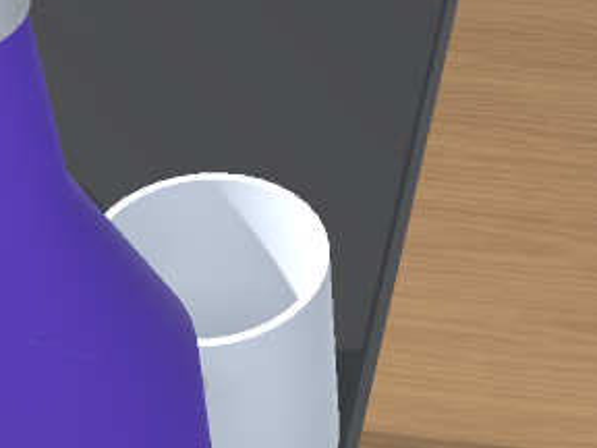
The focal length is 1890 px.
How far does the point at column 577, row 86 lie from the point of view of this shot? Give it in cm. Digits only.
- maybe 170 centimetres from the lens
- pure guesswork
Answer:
217
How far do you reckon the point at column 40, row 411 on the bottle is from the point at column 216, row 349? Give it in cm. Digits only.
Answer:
17.7
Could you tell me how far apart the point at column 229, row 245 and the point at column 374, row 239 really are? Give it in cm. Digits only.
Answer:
9.6
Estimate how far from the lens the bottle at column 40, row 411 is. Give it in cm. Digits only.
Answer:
39.3
